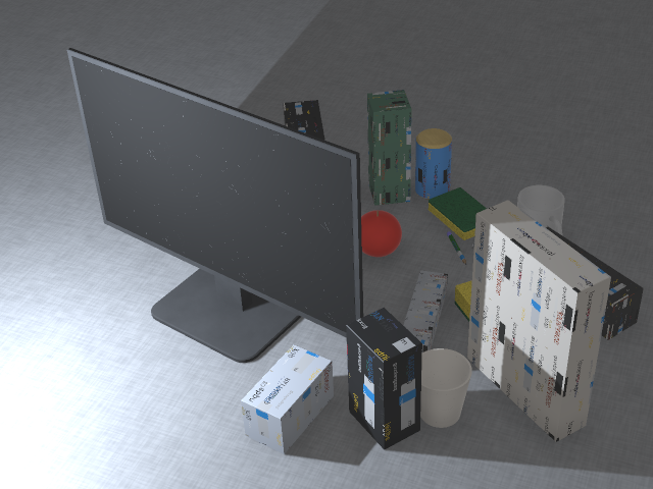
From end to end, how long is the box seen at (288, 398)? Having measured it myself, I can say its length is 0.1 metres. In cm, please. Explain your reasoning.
Real span ≈ 10.0 cm (your figure)
So the length is 10.0 cm.
